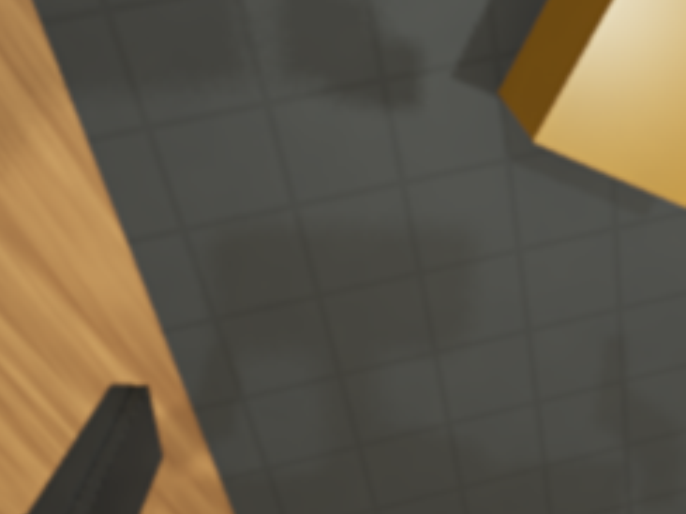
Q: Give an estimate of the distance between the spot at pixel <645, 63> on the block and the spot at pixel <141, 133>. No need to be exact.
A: 13 centimeters
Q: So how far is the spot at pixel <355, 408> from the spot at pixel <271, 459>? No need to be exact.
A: 4 centimeters
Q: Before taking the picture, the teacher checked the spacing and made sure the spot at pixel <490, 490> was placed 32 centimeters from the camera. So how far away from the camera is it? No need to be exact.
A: 32 centimeters
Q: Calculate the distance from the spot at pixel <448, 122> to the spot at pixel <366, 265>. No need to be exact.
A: 5 centimeters
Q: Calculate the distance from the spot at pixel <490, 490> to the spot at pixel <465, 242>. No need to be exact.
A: 11 centimeters
